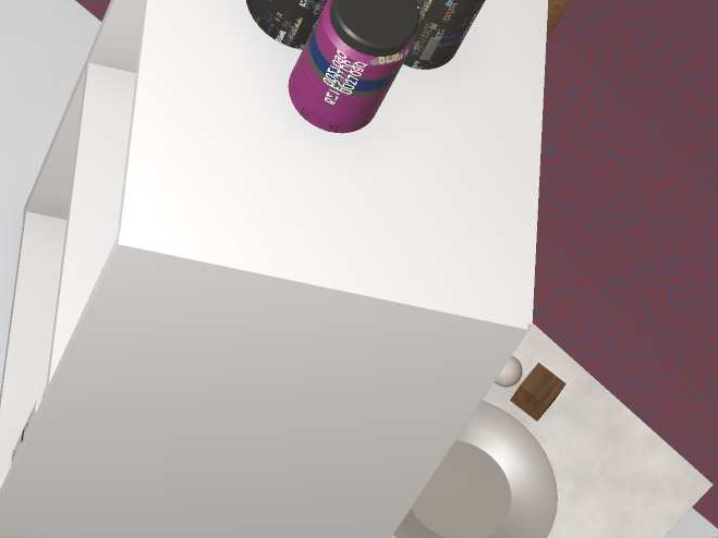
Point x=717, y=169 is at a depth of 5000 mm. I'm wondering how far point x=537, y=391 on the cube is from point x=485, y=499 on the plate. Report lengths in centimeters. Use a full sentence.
Point x=485, y=499 on the plate and point x=537, y=391 on the cube are 11 centimeters apart.
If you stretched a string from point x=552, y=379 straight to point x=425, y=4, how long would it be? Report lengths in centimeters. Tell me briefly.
Straight-line distance, point x=552, y=379 to point x=425, y=4: 63 centimeters.
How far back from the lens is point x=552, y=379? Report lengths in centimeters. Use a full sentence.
Along the camera's viewing axis, point x=552, y=379 is 355 centimeters out.
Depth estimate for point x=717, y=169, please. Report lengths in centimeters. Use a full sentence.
Point x=717, y=169 is at a depth of 500 centimeters.
